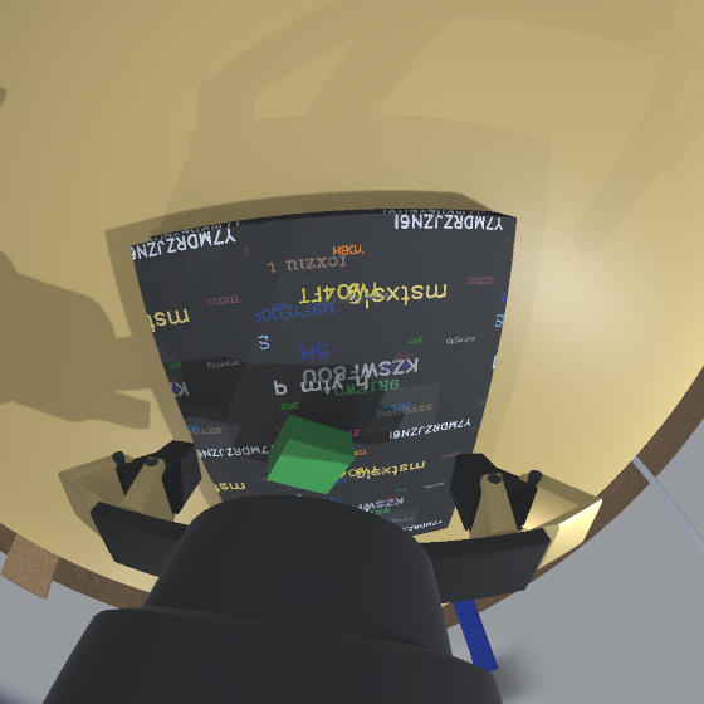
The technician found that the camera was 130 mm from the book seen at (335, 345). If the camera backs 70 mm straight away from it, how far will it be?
200 mm.
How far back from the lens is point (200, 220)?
Around 115 mm.
